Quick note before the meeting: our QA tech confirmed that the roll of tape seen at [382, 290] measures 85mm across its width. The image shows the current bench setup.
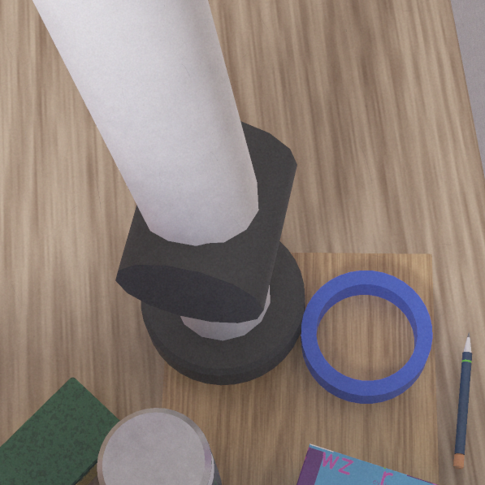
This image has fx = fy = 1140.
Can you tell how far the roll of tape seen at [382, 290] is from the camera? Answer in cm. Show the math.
Physical size ≈ 8.5 cm (given)
Edge pixels: (301, 337), (431, 337)
Size in the image = 431 - 301 = 130 px
Distance = focal length * physical size / size in the image = 1140 * 8.5 / 130 = 74.5 cm
